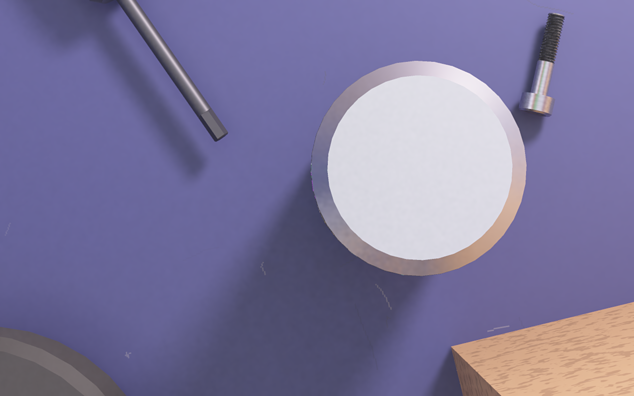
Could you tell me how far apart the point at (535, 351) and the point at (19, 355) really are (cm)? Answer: 16.1
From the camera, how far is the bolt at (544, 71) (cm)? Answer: 45.7
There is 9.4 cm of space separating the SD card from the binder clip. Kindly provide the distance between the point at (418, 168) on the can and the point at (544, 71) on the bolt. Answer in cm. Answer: 14.1
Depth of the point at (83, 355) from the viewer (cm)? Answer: 46.4
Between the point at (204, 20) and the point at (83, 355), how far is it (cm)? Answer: 12.2
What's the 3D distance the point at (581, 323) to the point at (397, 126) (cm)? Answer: 13.9
